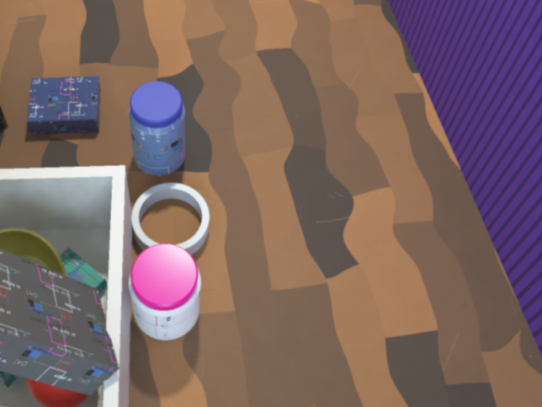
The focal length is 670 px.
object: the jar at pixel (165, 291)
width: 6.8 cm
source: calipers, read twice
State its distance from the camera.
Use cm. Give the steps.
Actual size ≈ 6.8 cm (given)
Endpoints: (130, 291), (199, 291)
Size in the image = 199 − 130 = 69 px
Distance from the camera = focal length × actual size / size in the image = 670 × 6.8 / 69 = 66.0 cm
